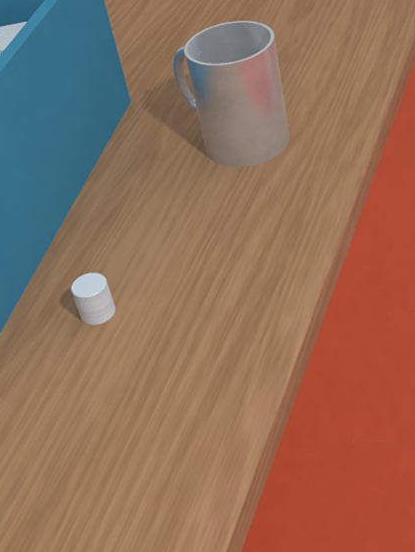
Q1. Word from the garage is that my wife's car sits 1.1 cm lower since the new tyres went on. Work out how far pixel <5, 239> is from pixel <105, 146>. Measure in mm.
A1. 224 millimeters.

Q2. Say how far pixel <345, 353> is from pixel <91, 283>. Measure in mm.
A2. 1027 millimeters.

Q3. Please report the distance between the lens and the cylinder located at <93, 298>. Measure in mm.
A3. 736 millimeters.

